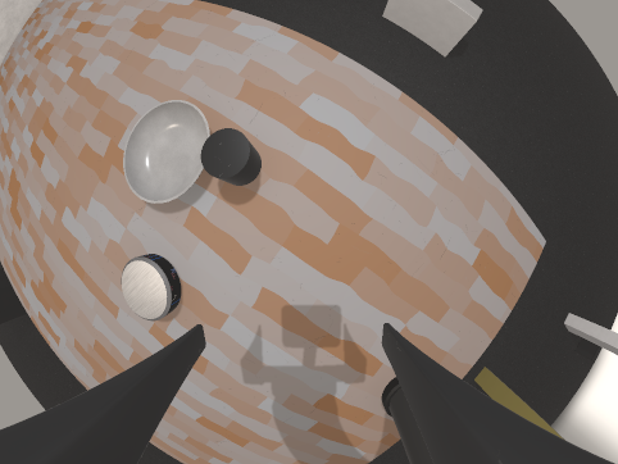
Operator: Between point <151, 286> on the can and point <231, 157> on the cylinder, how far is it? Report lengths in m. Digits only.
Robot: 0.183
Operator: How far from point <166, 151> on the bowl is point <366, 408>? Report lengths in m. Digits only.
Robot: 0.462
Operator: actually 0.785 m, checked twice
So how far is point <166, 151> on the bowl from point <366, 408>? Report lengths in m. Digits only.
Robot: 0.785
